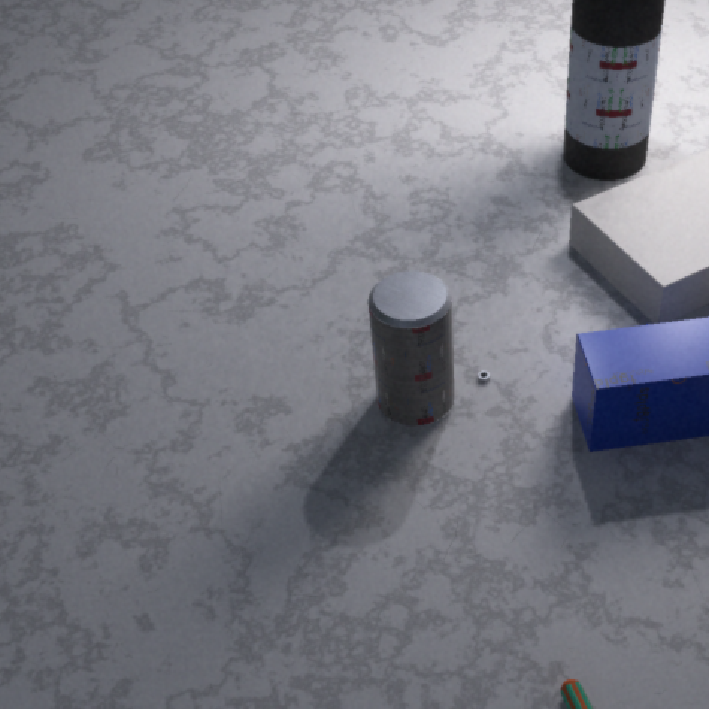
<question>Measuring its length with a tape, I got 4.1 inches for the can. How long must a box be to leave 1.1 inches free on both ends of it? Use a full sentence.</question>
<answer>It works out to 6.3 inches.</answer>
